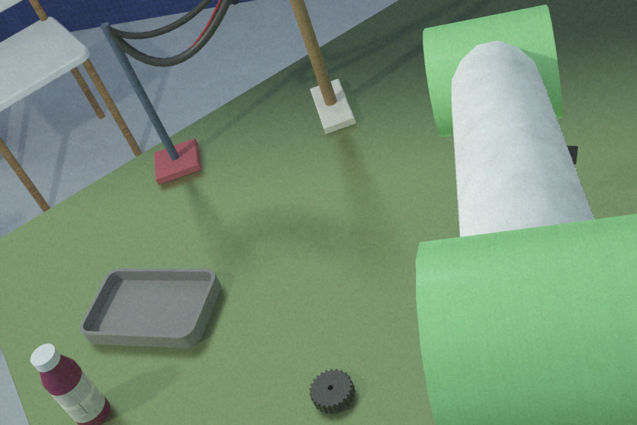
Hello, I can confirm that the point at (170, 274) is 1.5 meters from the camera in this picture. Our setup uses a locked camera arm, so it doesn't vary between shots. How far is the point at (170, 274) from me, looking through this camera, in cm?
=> 150 cm
